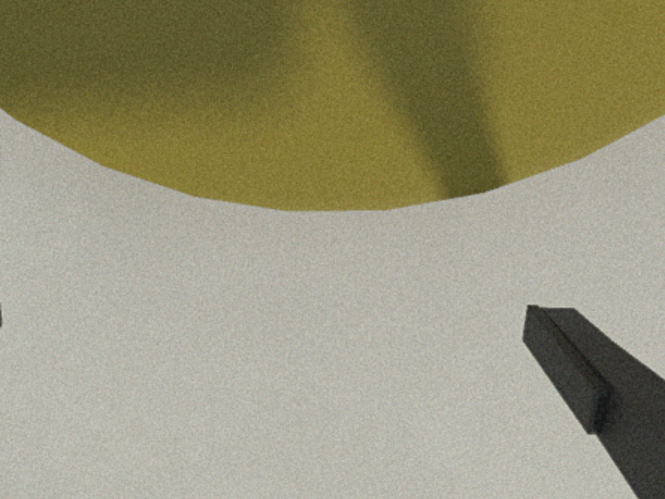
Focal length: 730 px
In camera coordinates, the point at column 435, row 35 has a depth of 163 mm.
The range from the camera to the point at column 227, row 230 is 187 mm.
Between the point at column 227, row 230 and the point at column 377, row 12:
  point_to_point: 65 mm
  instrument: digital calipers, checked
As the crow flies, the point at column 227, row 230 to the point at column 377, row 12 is 65 mm.
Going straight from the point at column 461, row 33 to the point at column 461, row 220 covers 48 mm.
